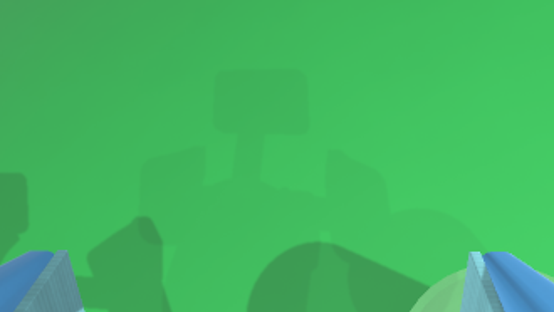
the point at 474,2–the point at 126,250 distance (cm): 30
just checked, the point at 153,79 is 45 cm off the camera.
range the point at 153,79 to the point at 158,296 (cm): 20
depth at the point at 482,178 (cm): 29
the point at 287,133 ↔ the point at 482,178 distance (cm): 13
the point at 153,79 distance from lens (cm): 45
